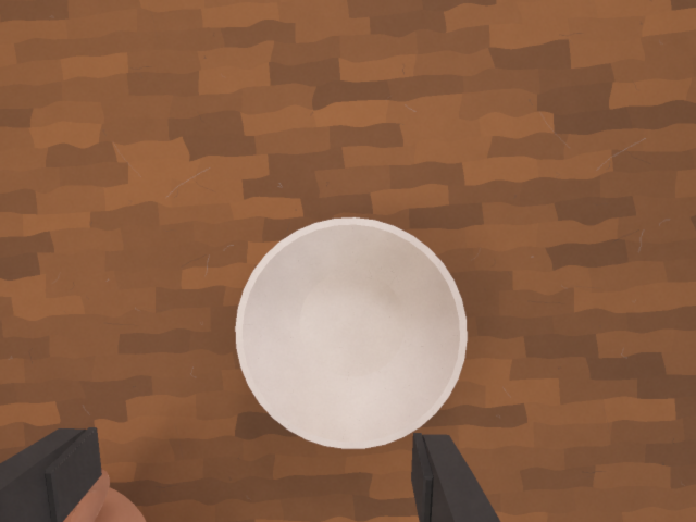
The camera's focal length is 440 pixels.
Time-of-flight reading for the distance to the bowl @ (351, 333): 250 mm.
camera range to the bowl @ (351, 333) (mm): 250
